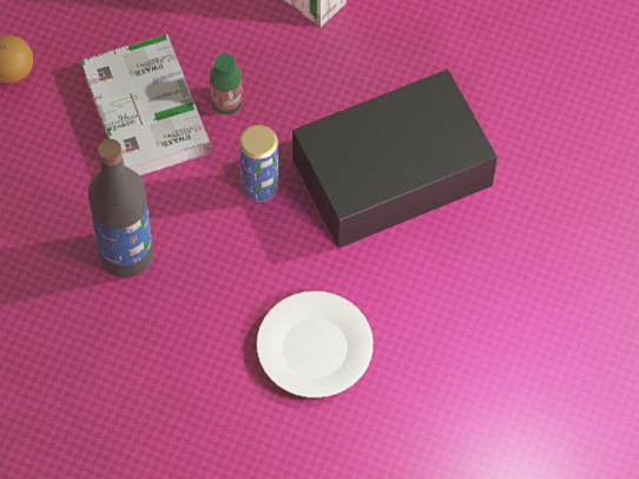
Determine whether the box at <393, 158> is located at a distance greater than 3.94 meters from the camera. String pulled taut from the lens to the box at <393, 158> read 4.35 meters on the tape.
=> Yes
